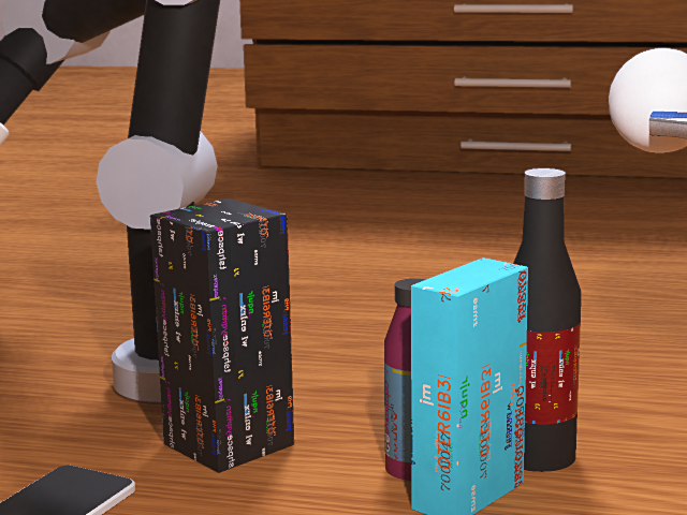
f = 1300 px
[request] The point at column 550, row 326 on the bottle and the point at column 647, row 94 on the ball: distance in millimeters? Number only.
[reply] 231
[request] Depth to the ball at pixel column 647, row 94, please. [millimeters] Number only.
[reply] 809
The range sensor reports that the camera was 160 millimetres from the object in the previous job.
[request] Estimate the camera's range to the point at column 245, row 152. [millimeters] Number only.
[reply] 2243
